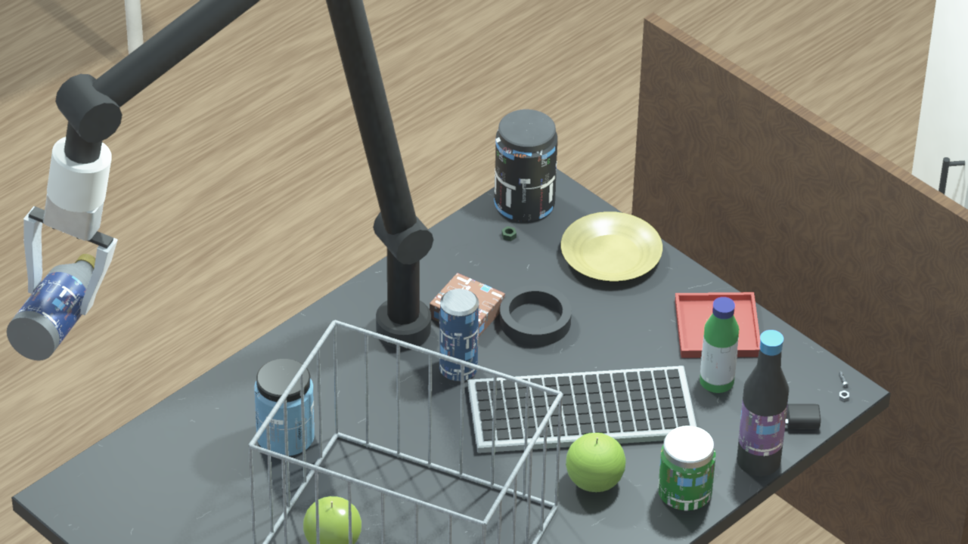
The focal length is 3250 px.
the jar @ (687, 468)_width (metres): 0.07
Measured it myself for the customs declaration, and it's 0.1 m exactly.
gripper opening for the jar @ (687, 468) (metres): 0.1
